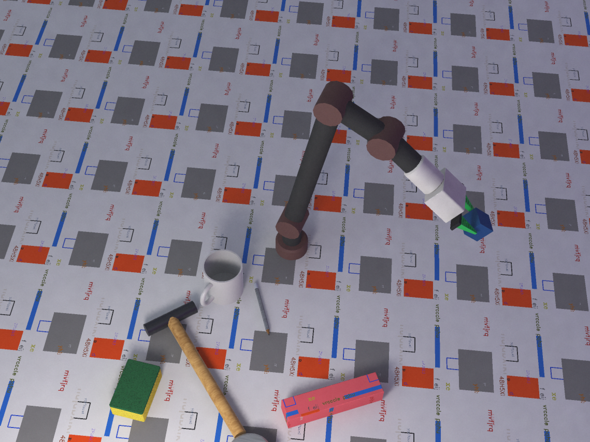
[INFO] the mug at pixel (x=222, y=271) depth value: 1.8 metres
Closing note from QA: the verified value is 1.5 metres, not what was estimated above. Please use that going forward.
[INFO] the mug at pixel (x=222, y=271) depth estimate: 1.5 metres
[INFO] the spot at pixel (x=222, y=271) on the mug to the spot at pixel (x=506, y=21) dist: 0.9 metres
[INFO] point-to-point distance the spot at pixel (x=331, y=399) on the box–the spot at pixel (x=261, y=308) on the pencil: 0.2 metres
